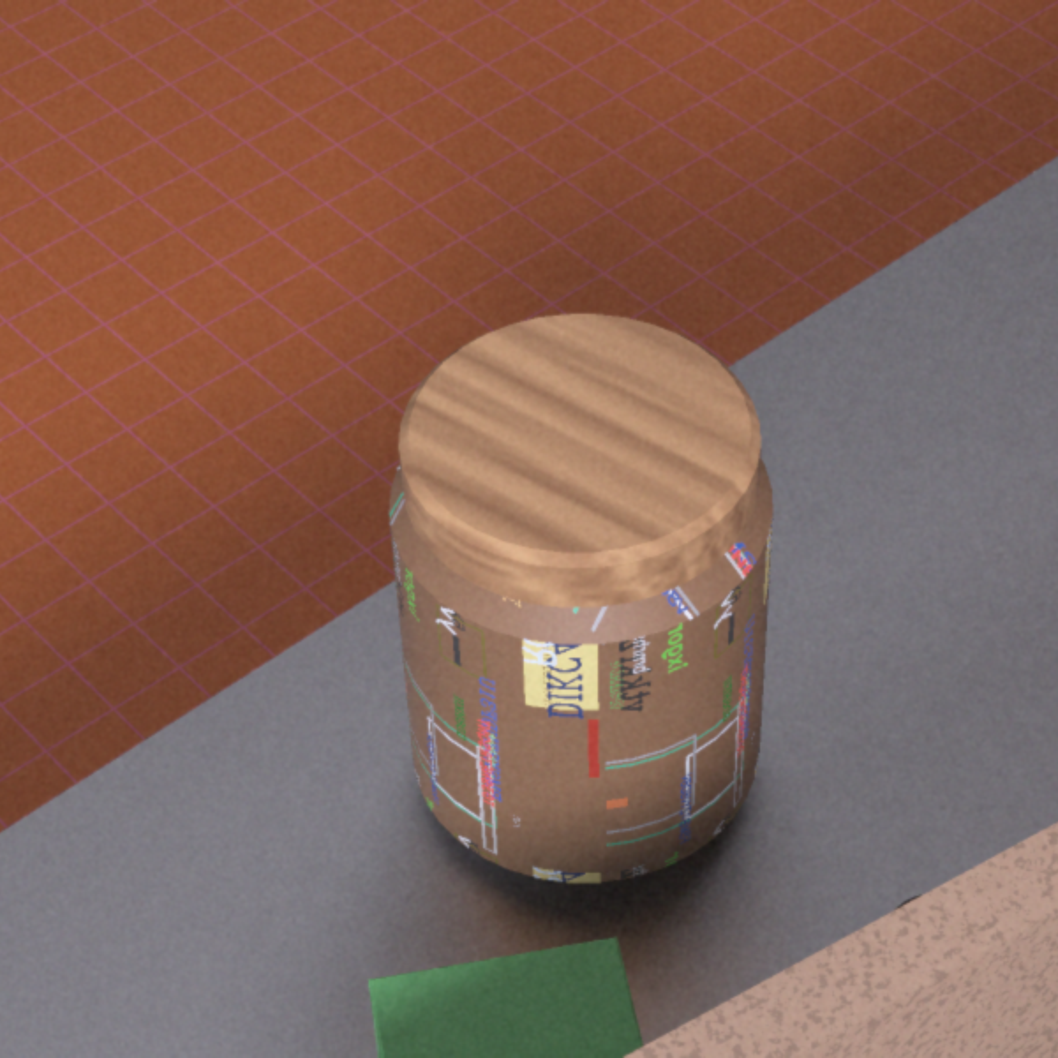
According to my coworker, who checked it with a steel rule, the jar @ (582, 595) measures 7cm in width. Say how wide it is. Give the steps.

True size = 7.0 cm (as stated)
Answer: 7.0 cm
